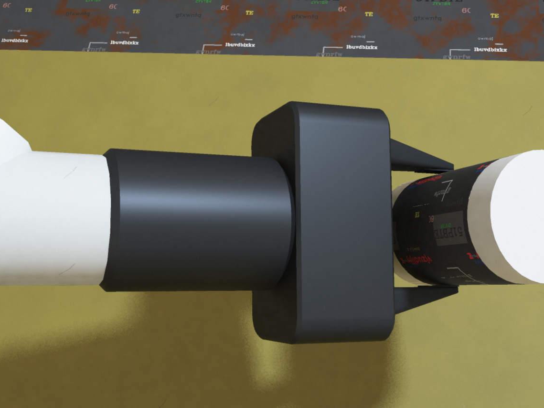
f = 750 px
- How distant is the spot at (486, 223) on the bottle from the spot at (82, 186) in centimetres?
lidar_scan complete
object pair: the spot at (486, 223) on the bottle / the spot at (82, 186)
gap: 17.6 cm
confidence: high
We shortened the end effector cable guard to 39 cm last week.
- 17.6 cm
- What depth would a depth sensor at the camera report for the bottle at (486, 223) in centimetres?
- The camera is 33.4 cm from the bottle at (486, 223).
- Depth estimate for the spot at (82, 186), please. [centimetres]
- 31.4 cm.
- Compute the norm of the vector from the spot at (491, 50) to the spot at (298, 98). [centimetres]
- Straight line: 112.8 cm.
